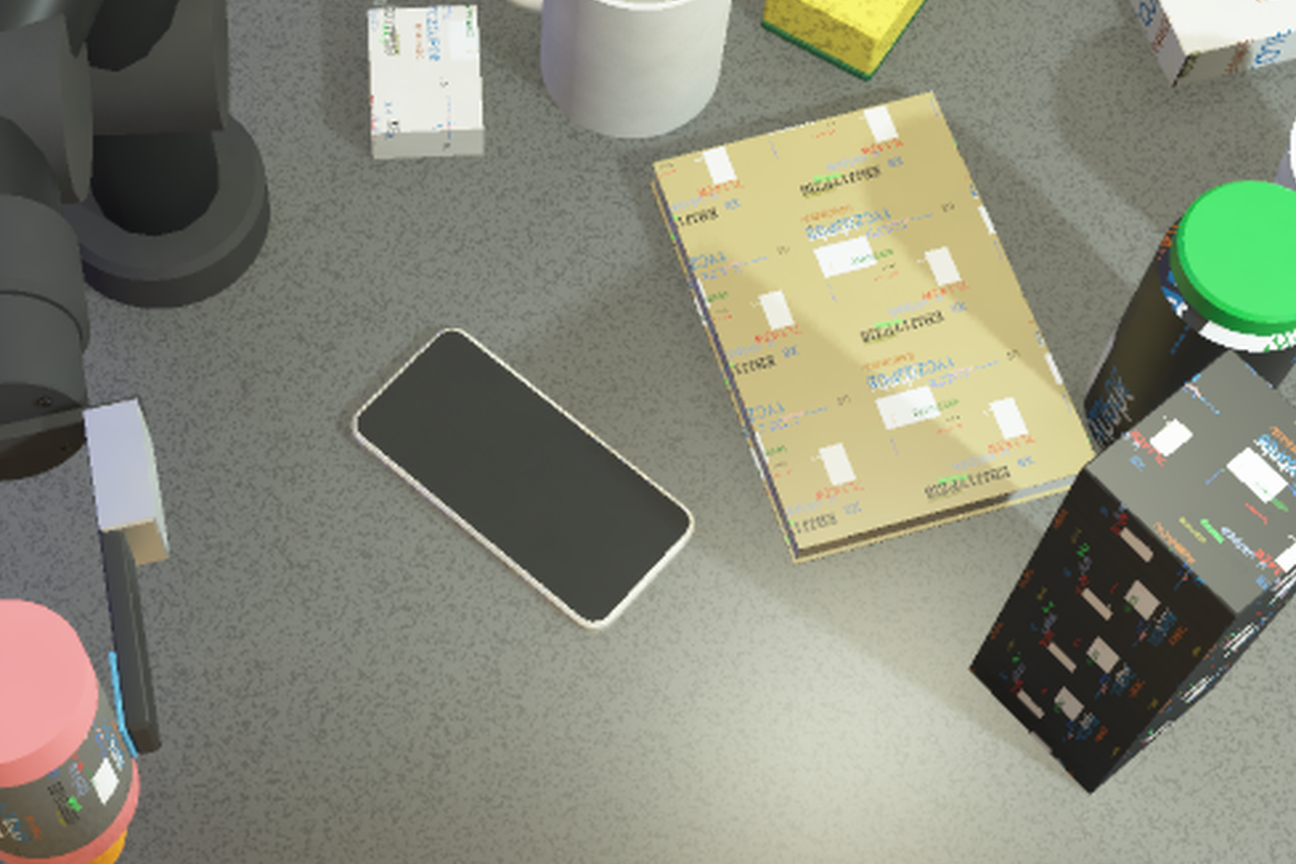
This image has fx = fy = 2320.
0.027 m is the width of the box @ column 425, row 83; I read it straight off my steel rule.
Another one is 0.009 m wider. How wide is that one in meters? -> 0.036 m.
